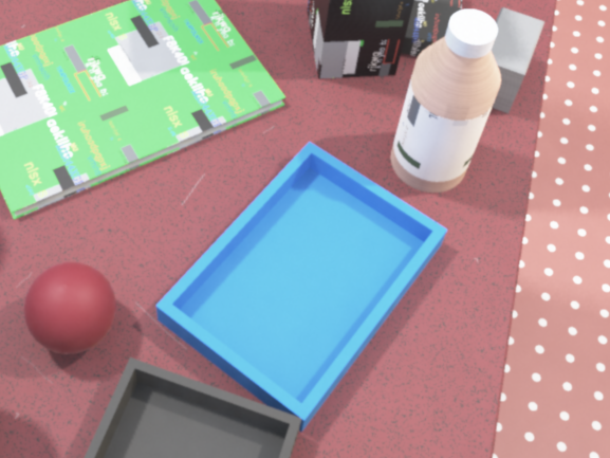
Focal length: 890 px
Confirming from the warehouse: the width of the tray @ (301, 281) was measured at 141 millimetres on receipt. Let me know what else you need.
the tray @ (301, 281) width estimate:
141 millimetres
